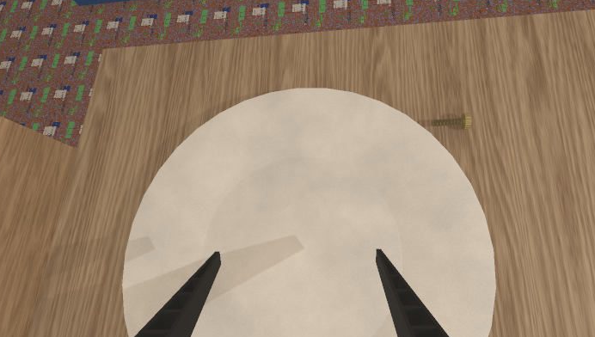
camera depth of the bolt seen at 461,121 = 22cm.
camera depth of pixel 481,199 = 21cm.
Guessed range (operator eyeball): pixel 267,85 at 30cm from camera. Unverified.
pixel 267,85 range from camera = 28cm.
